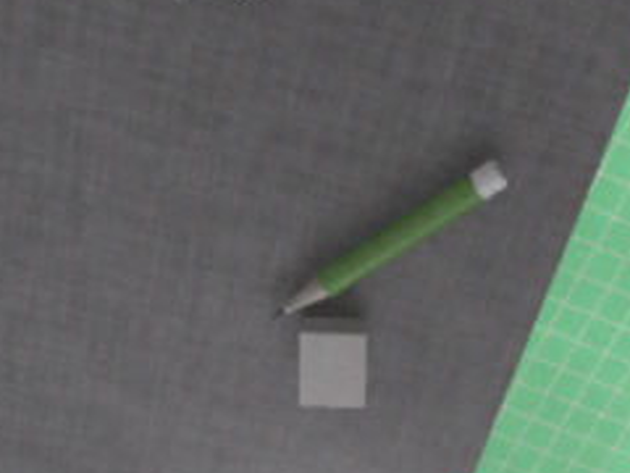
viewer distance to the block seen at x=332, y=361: 14.7 inches.
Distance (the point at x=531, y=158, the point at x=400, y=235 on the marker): 2.3 inches.
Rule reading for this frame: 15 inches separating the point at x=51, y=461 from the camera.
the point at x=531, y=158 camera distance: 12.7 inches.
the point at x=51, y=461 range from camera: 15 inches.
